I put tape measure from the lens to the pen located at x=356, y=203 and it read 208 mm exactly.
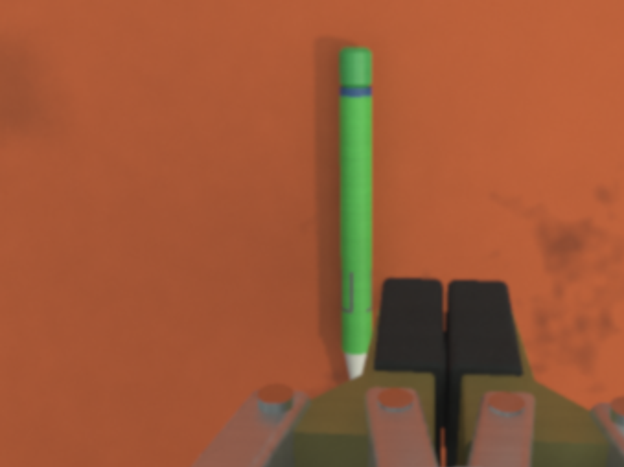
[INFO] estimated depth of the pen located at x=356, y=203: 208 mm
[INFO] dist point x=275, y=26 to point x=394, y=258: 62 mm
